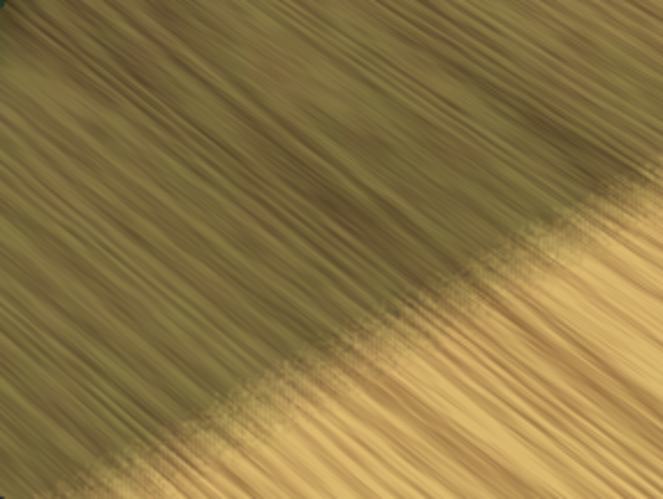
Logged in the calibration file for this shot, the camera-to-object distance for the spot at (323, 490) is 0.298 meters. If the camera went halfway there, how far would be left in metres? It works out to 0.149 meters.
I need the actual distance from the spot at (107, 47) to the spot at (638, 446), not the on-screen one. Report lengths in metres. Straight line: 0.097 meters.
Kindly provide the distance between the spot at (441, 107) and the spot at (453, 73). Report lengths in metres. It comes to 0.007 meters.
